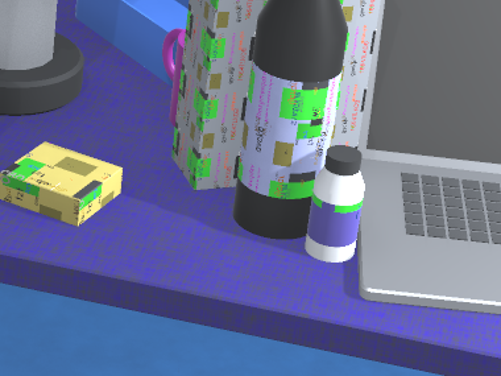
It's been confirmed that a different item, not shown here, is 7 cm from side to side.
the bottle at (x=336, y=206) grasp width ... 4 cm.
